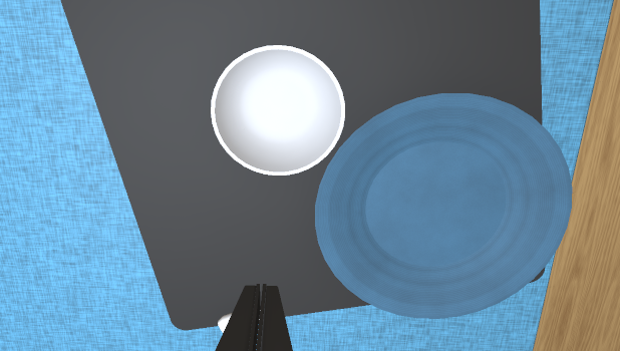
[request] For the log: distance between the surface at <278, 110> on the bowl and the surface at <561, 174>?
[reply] Roughly 8.8 inches
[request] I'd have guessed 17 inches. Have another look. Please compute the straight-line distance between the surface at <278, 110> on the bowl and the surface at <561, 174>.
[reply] Roughly 8.8 inches
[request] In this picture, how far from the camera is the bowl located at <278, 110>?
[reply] Roughly 14.5 inches
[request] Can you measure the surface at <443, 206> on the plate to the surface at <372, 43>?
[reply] Roughly 5.8 inches
